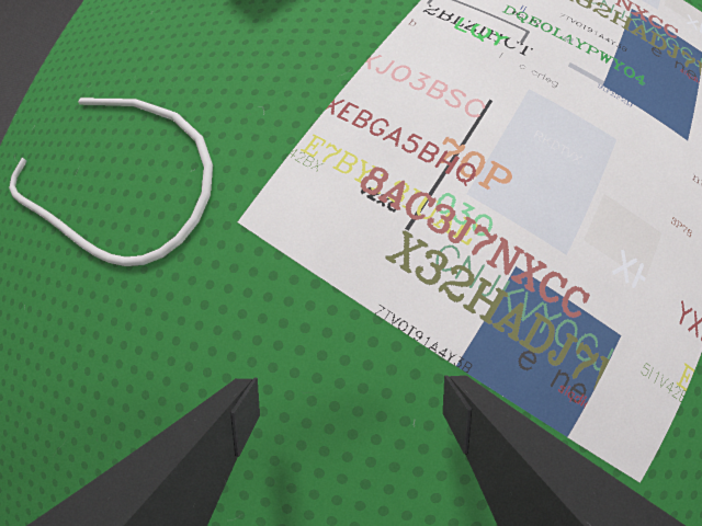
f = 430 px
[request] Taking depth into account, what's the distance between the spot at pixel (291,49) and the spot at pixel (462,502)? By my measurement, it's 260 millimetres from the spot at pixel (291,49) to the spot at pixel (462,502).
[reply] I get 260 millimetres.
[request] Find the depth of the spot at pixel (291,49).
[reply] Depth: 239 millimetres.
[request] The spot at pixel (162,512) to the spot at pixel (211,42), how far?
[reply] 275 millimetres
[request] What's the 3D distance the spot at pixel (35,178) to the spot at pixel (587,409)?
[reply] Straight line: 360 millimetres.
